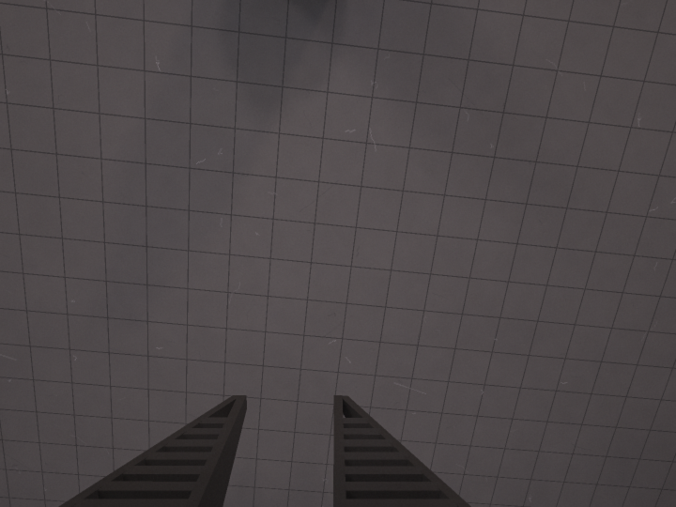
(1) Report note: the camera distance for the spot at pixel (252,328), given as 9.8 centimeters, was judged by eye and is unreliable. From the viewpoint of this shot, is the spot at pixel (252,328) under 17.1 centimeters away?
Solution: no
